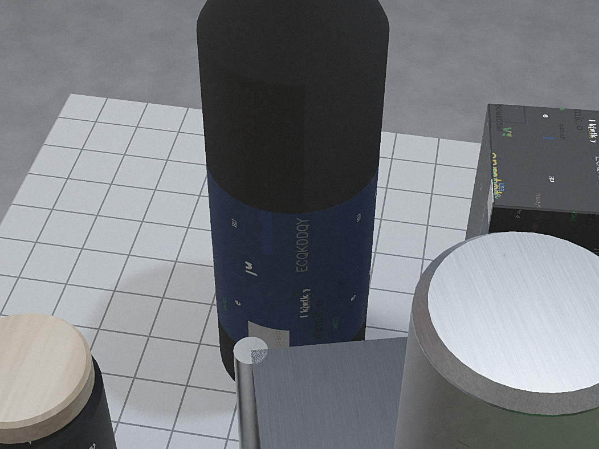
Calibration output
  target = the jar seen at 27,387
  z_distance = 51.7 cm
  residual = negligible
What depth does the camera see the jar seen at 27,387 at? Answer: 51.7 cm
